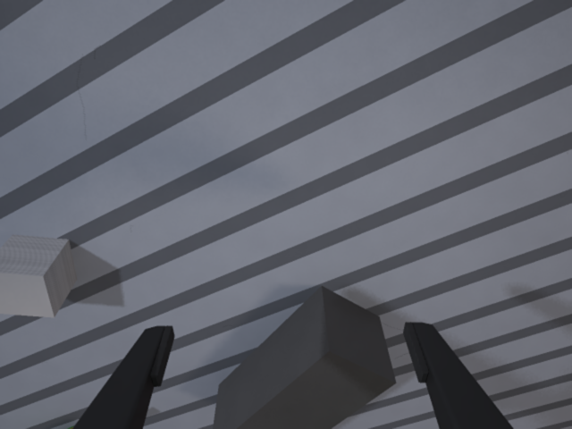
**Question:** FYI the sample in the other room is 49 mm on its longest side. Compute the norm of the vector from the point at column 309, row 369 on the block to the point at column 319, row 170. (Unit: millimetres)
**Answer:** 94

